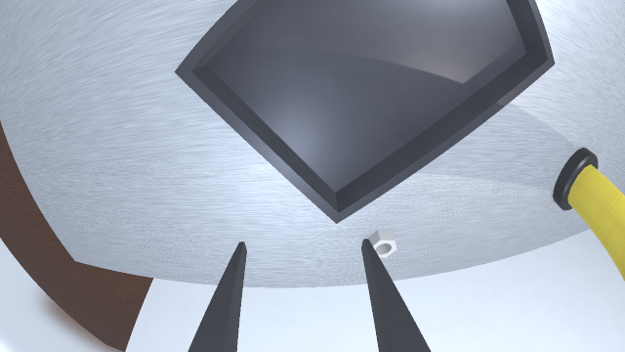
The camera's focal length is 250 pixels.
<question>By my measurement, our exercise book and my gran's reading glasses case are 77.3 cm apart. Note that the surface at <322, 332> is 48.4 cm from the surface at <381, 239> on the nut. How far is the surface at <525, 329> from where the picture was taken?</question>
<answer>About 49.5 cm</answer>
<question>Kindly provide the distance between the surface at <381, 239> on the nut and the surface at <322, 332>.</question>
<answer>48.4 cm</answer>
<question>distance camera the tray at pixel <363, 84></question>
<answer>About 21.6 cm</answer>
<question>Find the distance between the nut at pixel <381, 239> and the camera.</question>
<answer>About 30.7 cm</answer>
